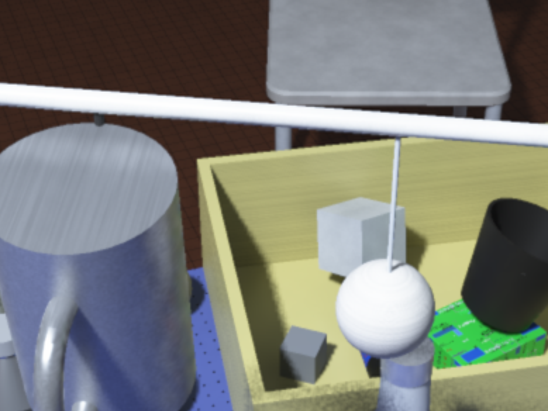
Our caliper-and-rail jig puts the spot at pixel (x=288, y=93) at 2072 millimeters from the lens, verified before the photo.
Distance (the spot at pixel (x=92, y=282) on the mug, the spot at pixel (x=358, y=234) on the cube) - 600 millimeters
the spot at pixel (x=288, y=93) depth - 2072 millimeters
